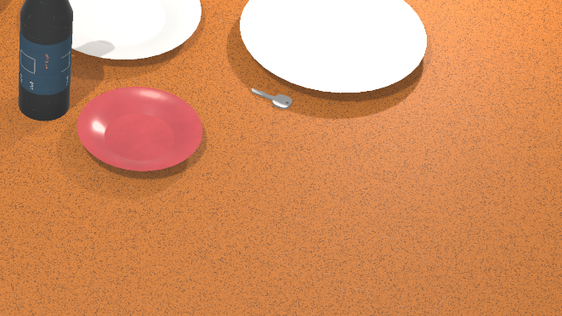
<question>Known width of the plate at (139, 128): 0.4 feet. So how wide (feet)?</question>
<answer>Using the given value, 0.4 feet.</answer>
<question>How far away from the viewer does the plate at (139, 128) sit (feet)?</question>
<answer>The camera is 6.9 feet from the plate at (139, 128).</answer>
